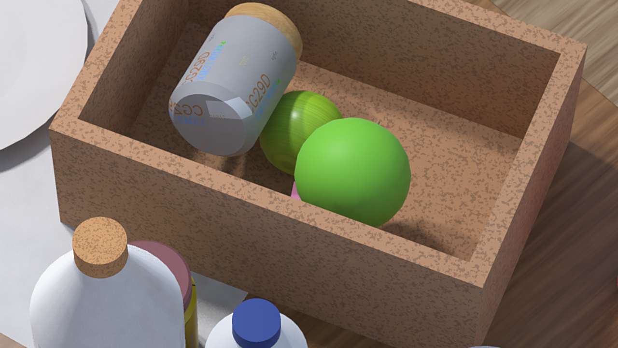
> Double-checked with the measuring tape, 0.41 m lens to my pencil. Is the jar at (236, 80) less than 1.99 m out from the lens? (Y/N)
Y
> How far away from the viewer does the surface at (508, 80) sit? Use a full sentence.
The surface at (508, 80) has a depth from the camera of 1.77 m.
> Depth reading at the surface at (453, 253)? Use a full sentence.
The surface at (453, 253) is at a depth of 1.77 m.
